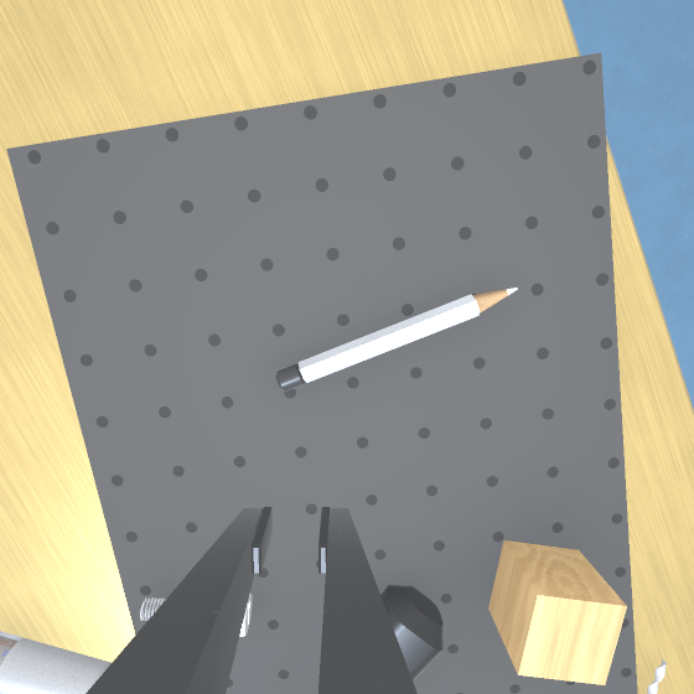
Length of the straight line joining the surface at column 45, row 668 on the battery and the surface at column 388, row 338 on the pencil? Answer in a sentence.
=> Going straight from the surface at column 45, row 668 on the battery to the surface at column 388, row 338 on the pencil covers 178 millimetres.
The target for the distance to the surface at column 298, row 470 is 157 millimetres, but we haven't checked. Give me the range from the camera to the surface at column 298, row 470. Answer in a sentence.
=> The camera is separated from the surface at column 298, row 470 by 172 millimetres.
